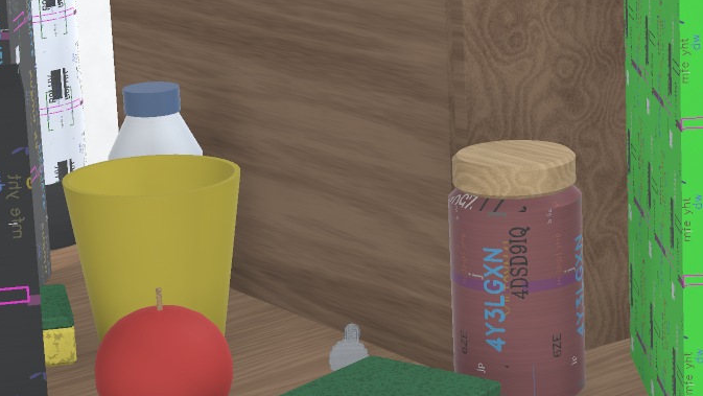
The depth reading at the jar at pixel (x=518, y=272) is 41 in.
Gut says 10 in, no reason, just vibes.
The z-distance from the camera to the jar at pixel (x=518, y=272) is 41 in.
